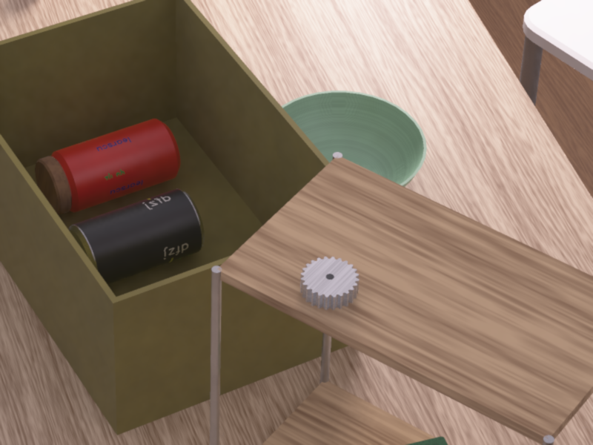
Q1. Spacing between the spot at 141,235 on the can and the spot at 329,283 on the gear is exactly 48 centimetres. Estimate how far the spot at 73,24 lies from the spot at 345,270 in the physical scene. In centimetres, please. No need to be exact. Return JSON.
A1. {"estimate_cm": 63}

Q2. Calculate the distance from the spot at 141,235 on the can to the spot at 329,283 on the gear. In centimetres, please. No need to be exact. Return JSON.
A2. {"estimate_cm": 48}

